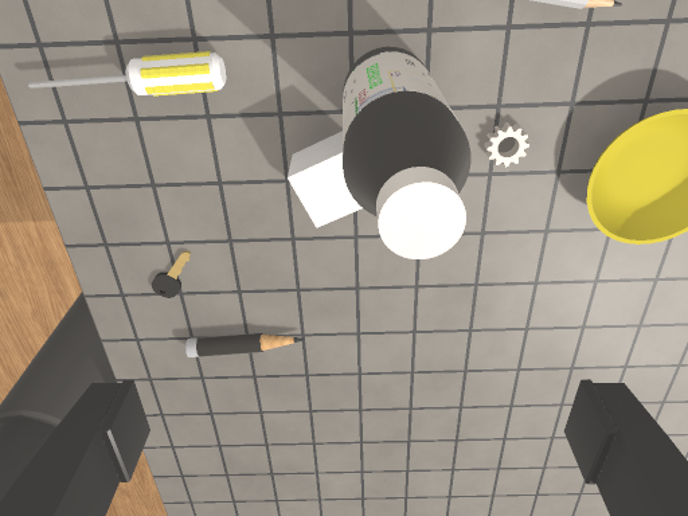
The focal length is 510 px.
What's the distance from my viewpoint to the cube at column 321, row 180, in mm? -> about 305 mm
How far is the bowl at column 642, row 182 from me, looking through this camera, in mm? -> about 342 mm
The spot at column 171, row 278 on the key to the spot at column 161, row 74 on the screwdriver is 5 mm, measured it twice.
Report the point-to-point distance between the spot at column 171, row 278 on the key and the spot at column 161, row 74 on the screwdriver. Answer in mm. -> About 155 mm, going by the photo. Is 5 mm a typo?
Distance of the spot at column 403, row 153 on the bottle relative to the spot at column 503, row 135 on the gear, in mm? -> about 158 mm
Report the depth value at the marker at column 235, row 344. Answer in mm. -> about 406 mm
